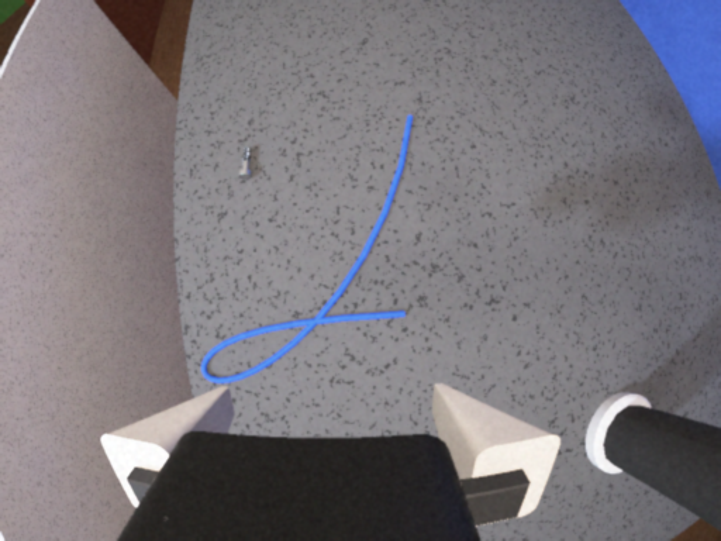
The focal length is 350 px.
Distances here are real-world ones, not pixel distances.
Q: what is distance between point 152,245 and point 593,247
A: About 944 millimeters
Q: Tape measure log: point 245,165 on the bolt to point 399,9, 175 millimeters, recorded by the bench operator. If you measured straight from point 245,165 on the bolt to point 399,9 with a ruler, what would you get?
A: 175 millimeters
